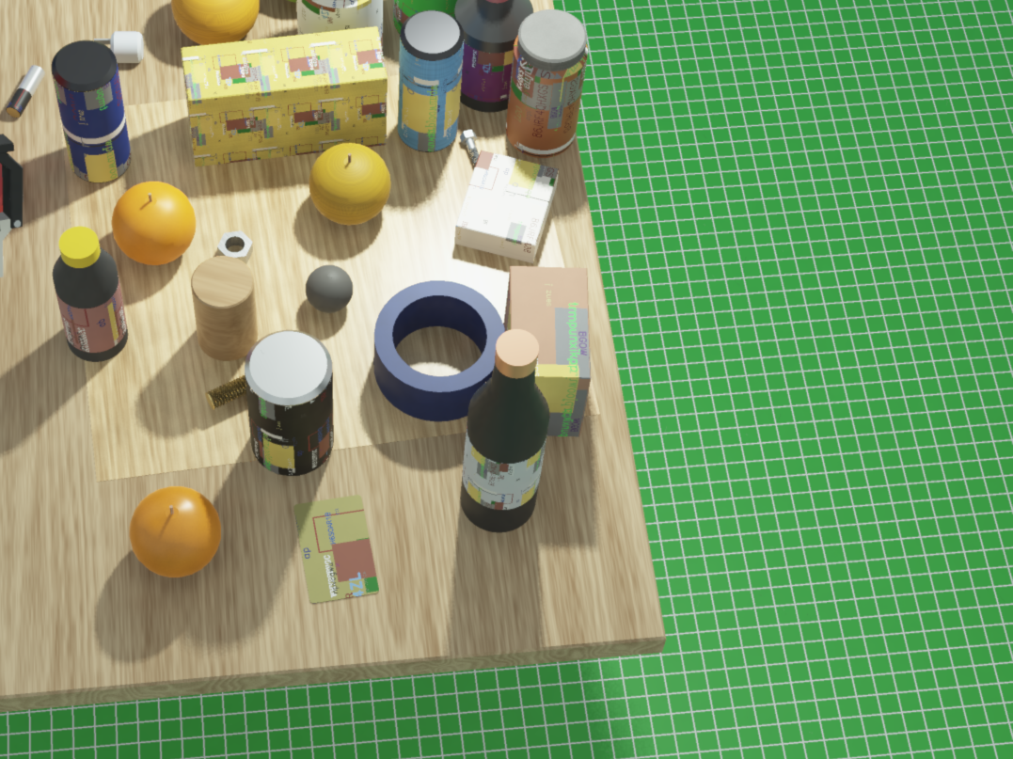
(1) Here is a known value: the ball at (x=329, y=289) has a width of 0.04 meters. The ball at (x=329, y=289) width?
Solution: 0.04 meters
